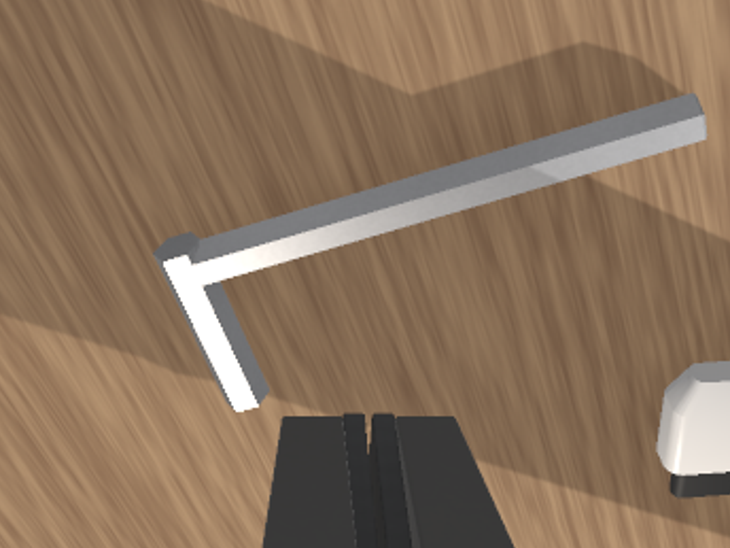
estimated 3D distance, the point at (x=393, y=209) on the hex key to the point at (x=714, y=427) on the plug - 7.3cm
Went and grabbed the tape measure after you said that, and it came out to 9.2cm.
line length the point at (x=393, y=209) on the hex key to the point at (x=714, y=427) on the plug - 9.2cm
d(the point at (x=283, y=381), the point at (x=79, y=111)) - 7.6cm
